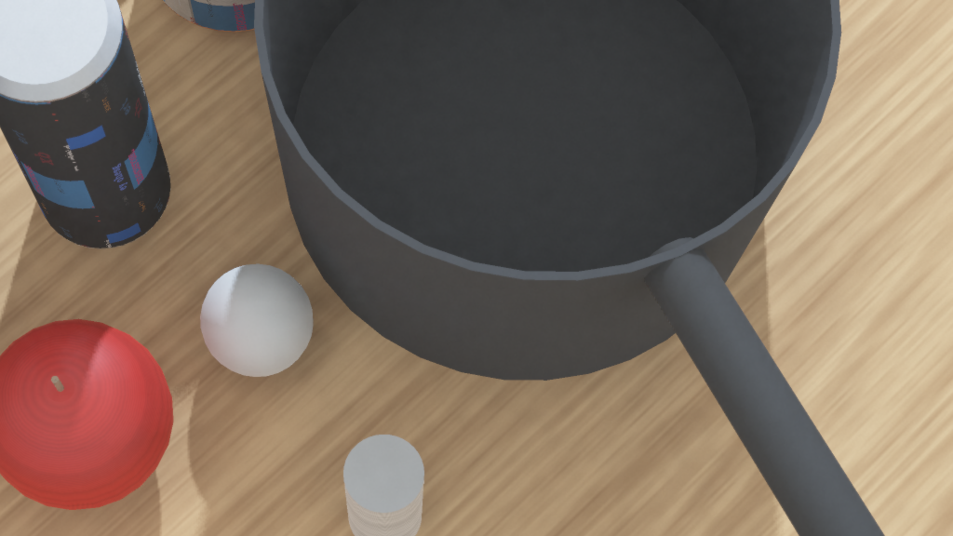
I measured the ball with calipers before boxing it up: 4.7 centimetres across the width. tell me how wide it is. It's 4.7 centimetres.
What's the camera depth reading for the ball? It's 69.7 centimetres away.
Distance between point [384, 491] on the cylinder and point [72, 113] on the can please 18.5 centimetres
